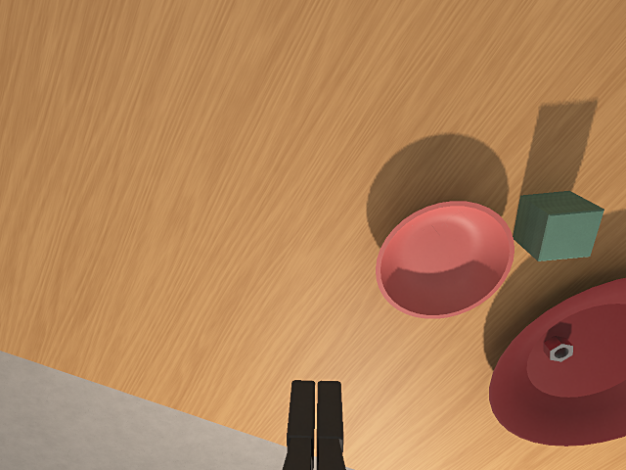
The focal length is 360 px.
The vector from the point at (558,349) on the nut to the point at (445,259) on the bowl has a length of 11.6 cm.
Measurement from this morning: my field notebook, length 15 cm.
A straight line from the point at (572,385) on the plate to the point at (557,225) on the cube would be 17.7 cm long.
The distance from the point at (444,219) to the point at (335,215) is 6.6 cm.
